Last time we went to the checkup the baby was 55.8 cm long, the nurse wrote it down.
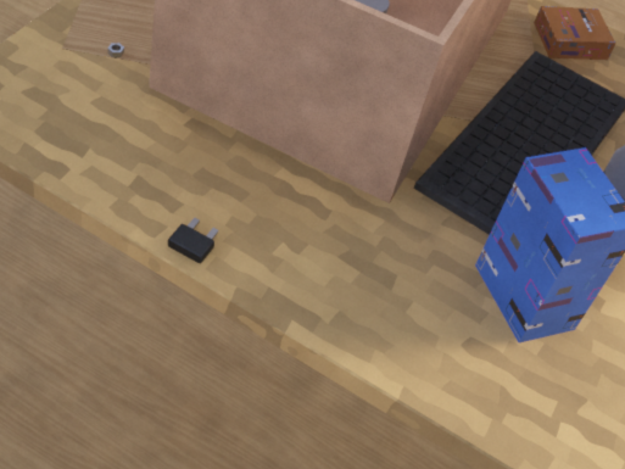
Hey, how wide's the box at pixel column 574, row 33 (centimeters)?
Probably around 9.1 cm.
